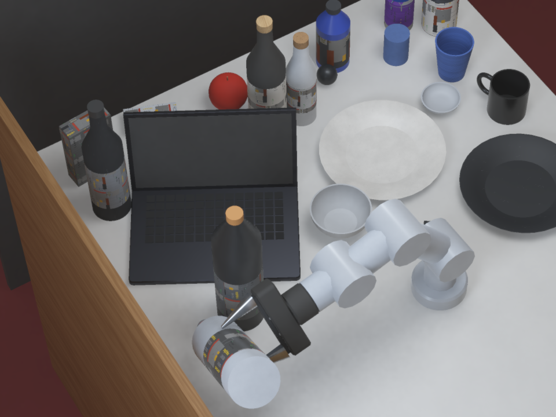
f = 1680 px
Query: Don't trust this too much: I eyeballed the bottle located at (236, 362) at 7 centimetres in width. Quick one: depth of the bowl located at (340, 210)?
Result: 322 centimetres
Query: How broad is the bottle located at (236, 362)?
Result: 9 centimetres
